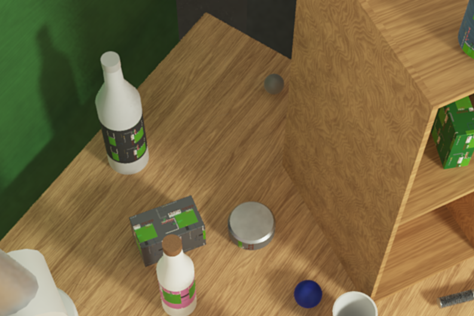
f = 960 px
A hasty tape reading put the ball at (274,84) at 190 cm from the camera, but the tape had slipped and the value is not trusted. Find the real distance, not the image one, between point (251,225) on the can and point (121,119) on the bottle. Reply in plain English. Somewhere around 29 cm.
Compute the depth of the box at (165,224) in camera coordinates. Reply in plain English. The camera is 164 cm from the box at (165,224).
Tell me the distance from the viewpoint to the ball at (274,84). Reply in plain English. It's roughly 182 cm from the lens.
